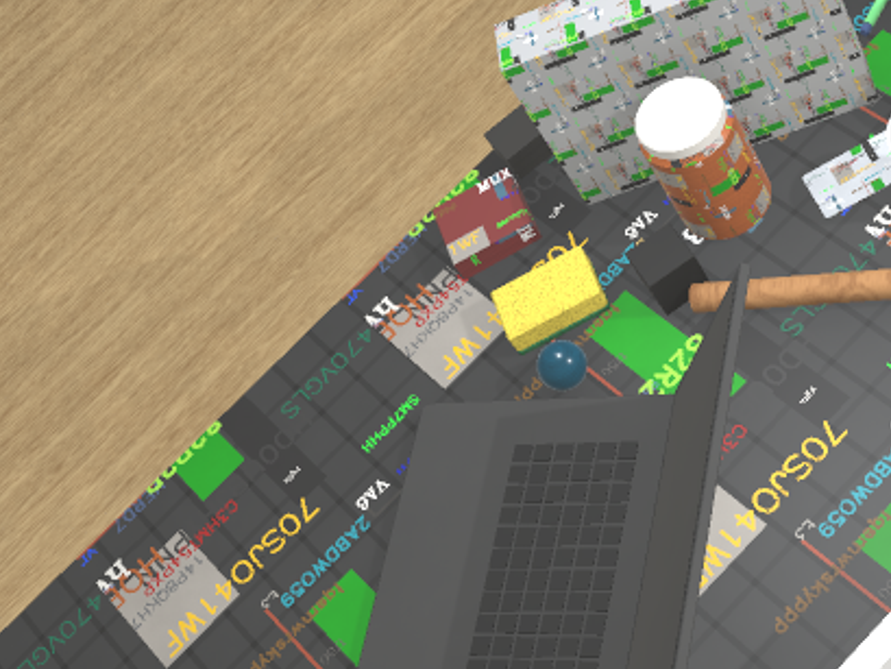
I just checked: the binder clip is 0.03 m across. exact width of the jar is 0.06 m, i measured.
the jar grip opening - 0.06 m.
